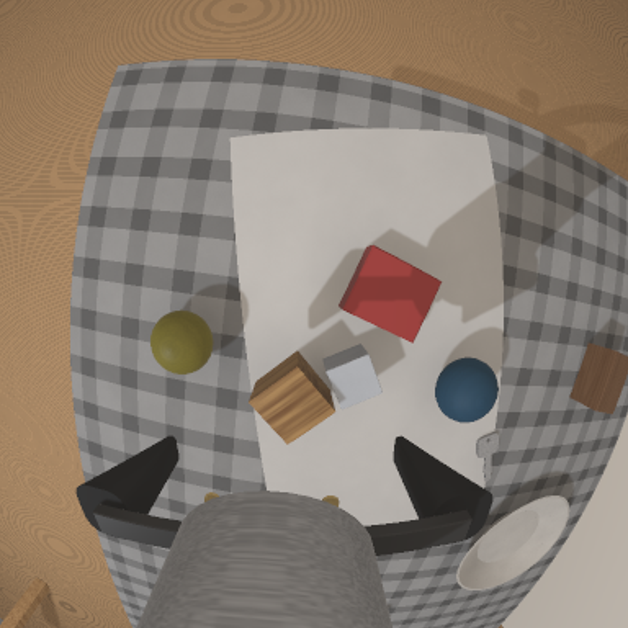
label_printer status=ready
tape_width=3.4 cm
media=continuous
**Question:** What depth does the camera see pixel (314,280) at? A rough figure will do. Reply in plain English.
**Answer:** The scene depth at pixel (314,280) is 23 cm.

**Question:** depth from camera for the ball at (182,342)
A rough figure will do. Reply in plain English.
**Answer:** The range from the camera to the ball at (182,342) is 19 cm.

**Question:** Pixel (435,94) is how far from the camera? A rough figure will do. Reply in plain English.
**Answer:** Pixel (435,94) has a depth from the camera of 21 cm.

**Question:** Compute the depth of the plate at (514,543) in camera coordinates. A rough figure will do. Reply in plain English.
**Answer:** The range from the camera to the plate at (514,543) is 28 cm.

